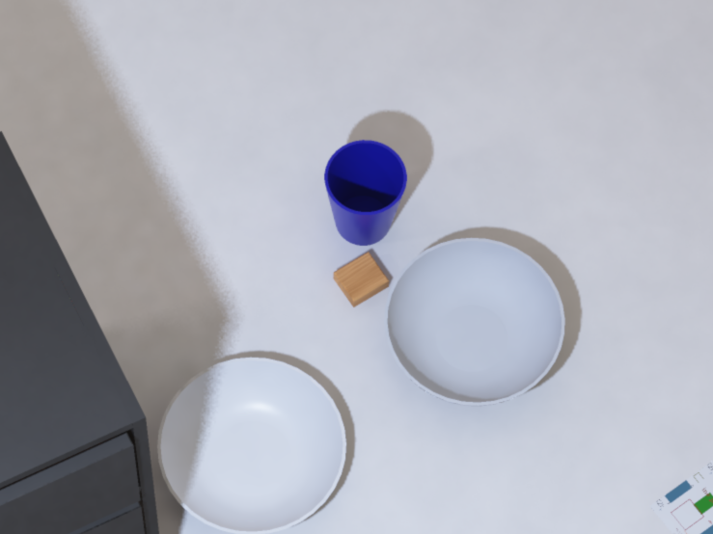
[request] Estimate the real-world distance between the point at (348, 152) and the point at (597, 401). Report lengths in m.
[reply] 0.33
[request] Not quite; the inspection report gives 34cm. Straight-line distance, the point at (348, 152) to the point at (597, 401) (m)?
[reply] 0.34
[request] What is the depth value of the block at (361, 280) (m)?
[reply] 3.09
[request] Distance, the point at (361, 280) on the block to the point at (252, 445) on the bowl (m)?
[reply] 0.2
